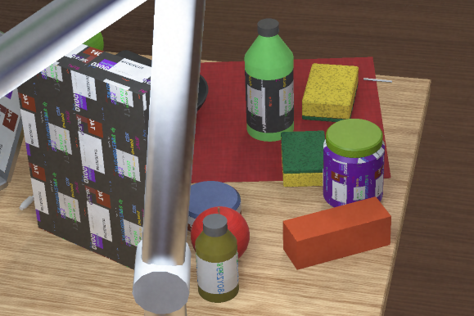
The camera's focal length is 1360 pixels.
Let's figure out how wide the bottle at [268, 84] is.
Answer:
7 cm.
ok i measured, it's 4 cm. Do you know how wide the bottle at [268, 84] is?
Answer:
4 cm.
